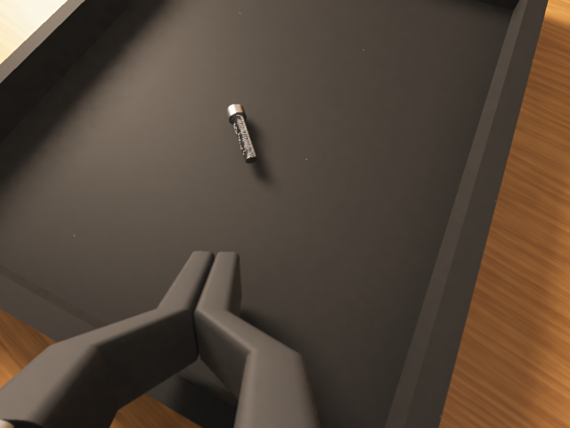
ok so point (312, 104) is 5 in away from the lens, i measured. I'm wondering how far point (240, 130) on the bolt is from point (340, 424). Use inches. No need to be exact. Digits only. 4
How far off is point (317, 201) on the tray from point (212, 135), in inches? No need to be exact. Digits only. 2
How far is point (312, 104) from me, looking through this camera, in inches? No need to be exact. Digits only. 5
